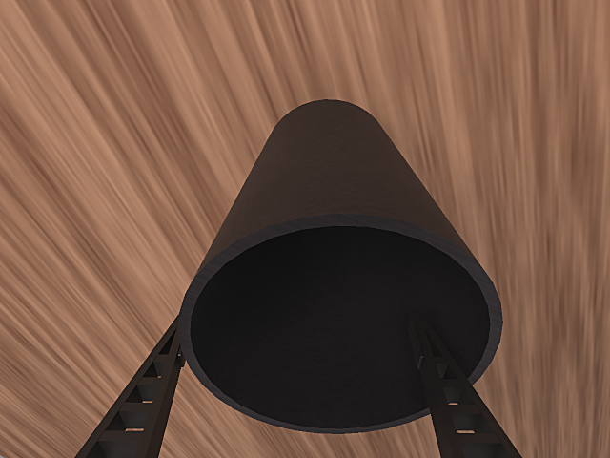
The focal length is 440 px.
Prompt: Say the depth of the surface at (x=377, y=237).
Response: 18.5cm.

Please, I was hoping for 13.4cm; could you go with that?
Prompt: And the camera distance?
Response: 18.5cm.

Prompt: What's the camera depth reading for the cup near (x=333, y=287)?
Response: 17.6cm.

